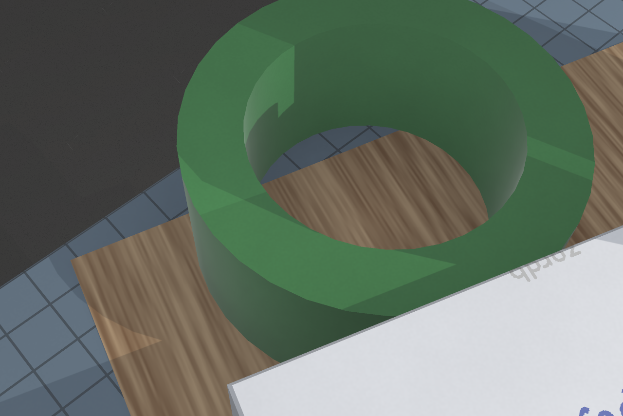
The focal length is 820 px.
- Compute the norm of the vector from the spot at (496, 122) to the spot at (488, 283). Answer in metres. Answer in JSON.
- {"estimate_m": 0.086}
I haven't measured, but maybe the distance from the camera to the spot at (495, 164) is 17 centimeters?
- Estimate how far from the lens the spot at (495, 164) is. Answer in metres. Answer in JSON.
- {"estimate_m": 0.249}
